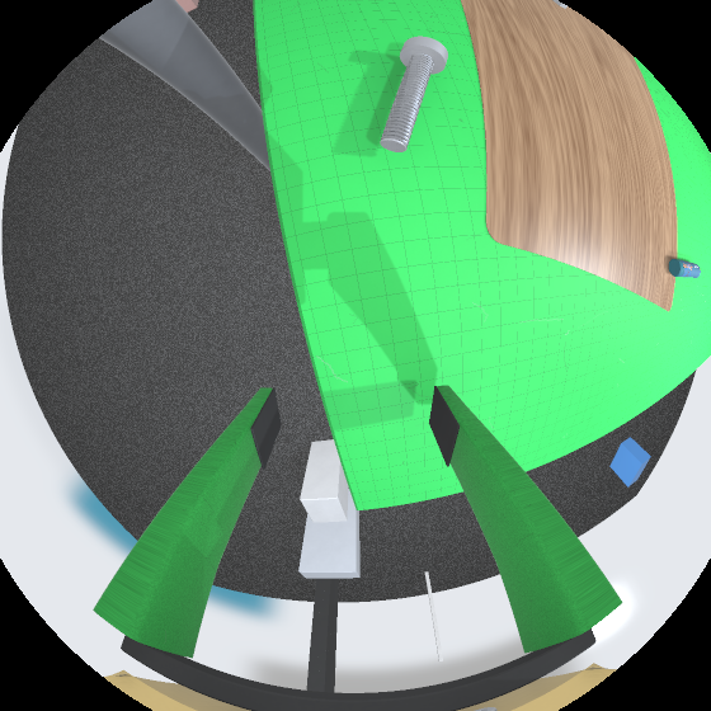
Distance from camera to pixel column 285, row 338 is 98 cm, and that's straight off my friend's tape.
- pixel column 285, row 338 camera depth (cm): 98
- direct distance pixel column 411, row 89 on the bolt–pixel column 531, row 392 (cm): 17
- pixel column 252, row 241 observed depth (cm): 84
